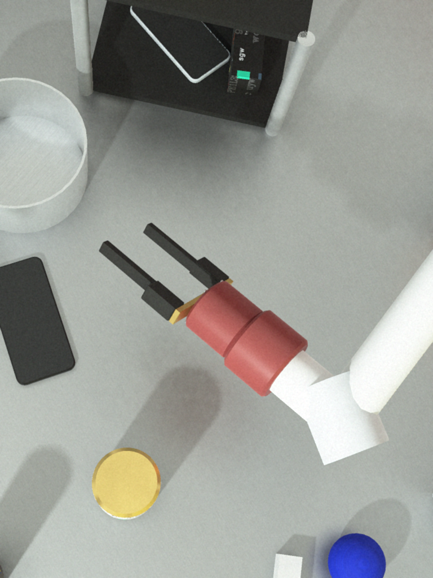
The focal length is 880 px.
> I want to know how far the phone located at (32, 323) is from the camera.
1079 mm from the camera.
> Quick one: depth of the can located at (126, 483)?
940 mm.
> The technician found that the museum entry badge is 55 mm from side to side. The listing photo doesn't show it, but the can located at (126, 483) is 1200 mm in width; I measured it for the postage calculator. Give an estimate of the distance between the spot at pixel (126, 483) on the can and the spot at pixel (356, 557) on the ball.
276 mm or so.
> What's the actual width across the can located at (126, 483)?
1200 mm can't be right. It looks like about 74 mm.
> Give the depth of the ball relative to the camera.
988 mm, roughly.
